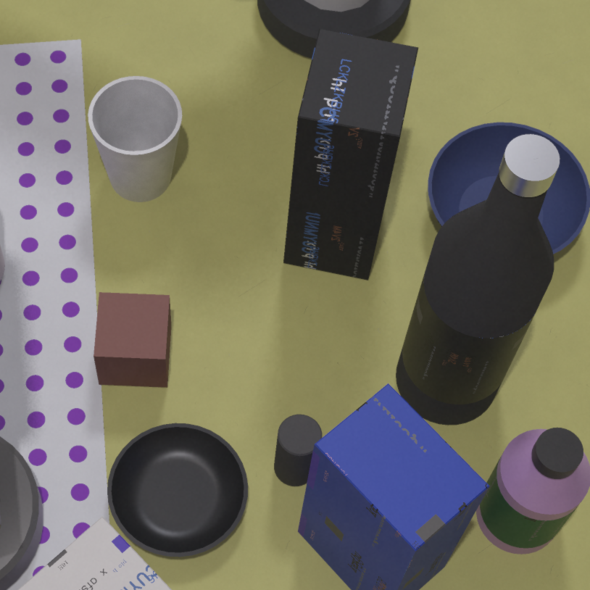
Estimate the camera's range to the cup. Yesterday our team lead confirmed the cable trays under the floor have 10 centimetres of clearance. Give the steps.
True size ≈ 9.6 cm
Opposite edges: (121, 78), (163, 192)
Size in pixels = sqrt((163 - 121)^2 + (192 - 78)^2) = 121 px
Focal length ≈ 1380 px
Distance from the camera = focal length * true size / size in pixels = 1380 * 9.6 / 121 = 109.5 cm
